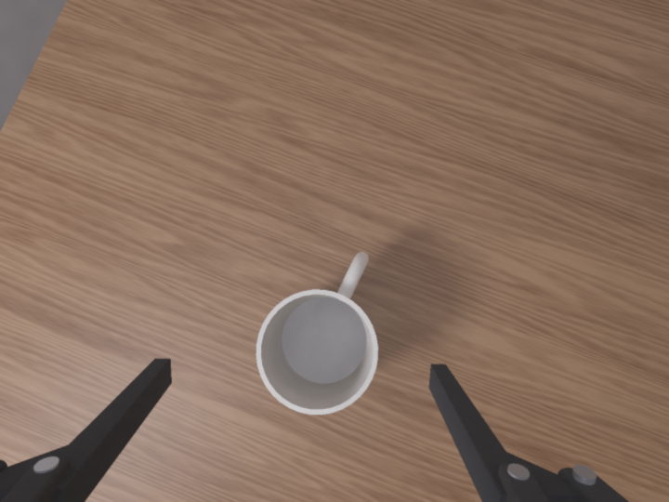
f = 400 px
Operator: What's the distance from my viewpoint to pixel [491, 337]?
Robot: 34.3 cm
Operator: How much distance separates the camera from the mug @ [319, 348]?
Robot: 34.2 cm
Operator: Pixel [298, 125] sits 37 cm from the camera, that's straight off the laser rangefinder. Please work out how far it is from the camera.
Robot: 37 cm
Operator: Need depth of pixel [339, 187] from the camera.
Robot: 36.1 cm
